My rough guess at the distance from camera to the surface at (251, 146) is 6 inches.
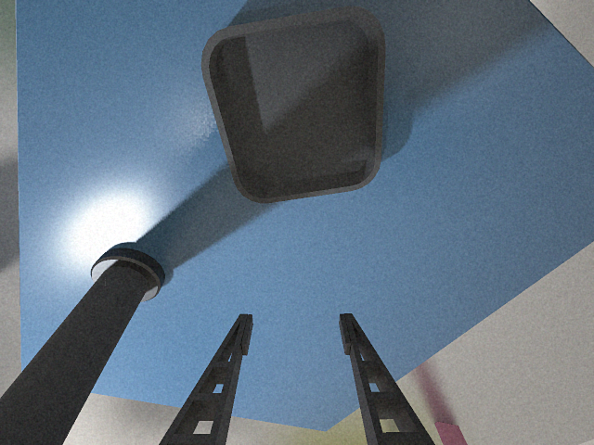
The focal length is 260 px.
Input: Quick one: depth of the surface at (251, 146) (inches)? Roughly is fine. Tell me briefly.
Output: The range from the camera to the surface at (251, 146) is 11 inches.
